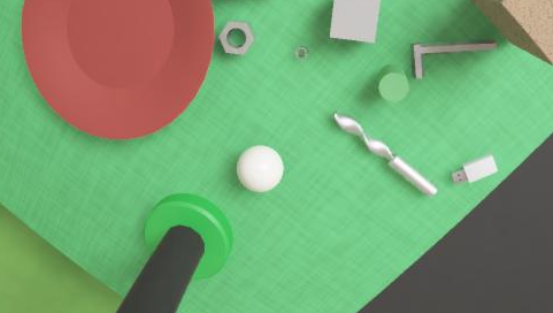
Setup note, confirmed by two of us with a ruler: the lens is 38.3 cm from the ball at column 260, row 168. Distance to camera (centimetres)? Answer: Based on your figure, 38.3 centimetres.
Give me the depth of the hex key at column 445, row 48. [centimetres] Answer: The depth is 34.8 centimetres.
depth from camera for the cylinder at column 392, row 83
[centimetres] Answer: It's 34.2 centimetres away.
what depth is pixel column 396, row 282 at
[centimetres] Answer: 132.3 centimetres.
